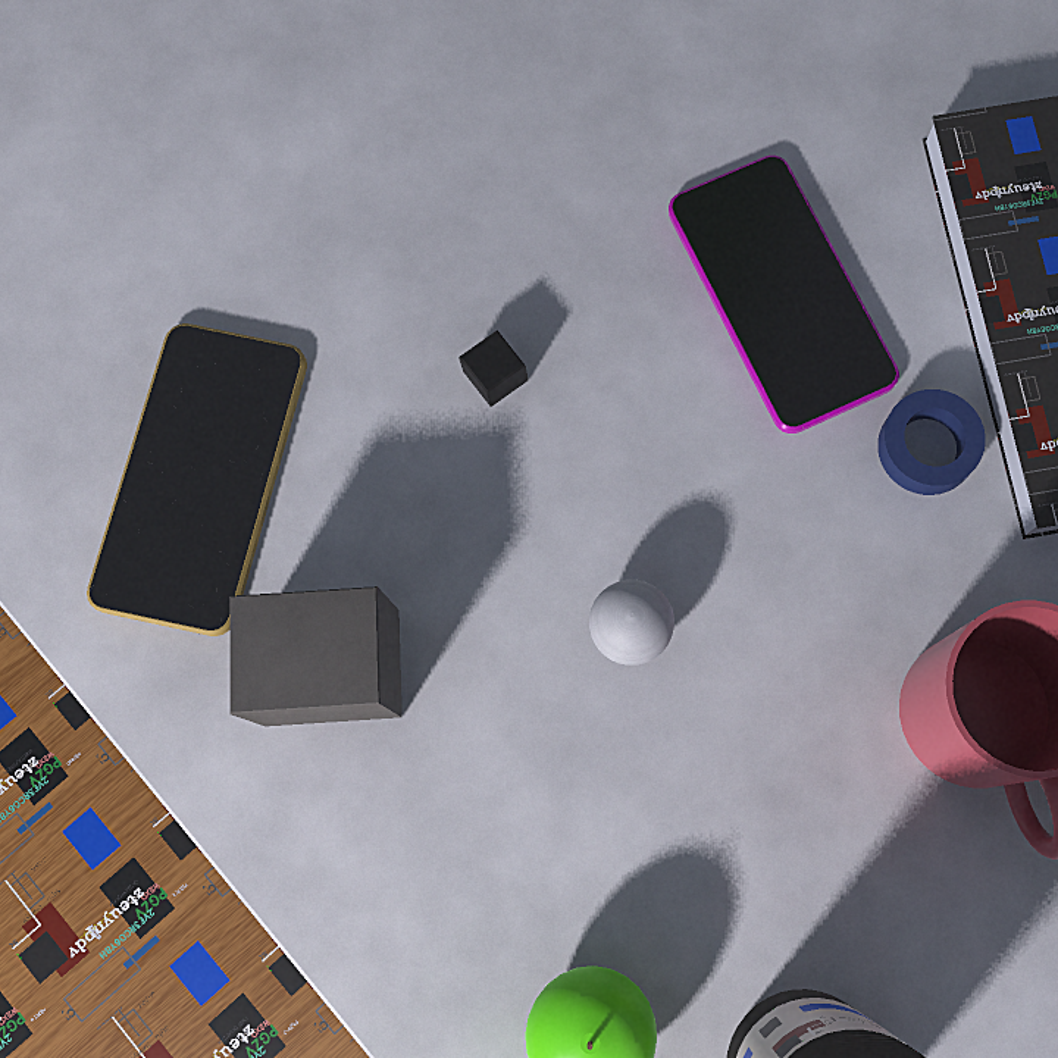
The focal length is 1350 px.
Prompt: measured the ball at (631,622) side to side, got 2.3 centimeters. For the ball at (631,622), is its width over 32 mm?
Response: no

